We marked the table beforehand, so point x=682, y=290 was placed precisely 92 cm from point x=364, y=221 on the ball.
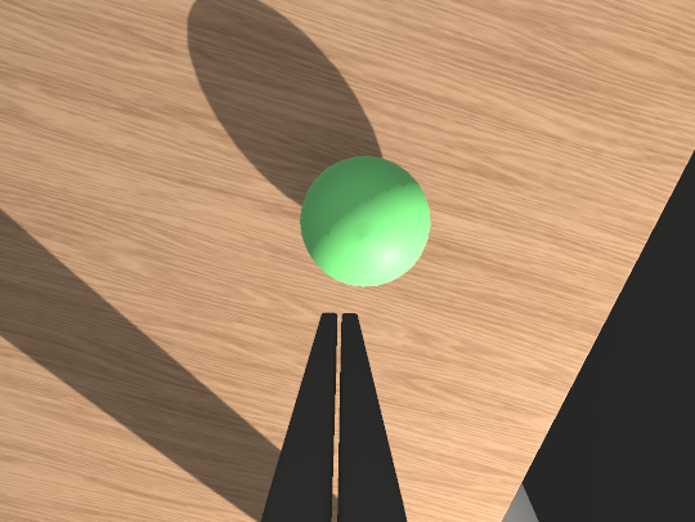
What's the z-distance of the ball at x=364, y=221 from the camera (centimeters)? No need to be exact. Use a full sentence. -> The ball at x=364, y=221 has a depth from the camera of 29 cm.
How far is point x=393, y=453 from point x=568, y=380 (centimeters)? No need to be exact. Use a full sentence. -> The Euclidean distance from point x=393, y=453 to point x=568, y=380 measures 17 cm.
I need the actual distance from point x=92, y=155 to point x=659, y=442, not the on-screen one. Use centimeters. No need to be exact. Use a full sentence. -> The straight-line distance between point x=92, y=155 and point x=659, y=442 is 103 cm.
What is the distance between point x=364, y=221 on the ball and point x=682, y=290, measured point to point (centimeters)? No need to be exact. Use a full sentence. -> The Euclidean distance from point x=364, y=221 on the ball to point x=682, y=290 measures 92 cm.
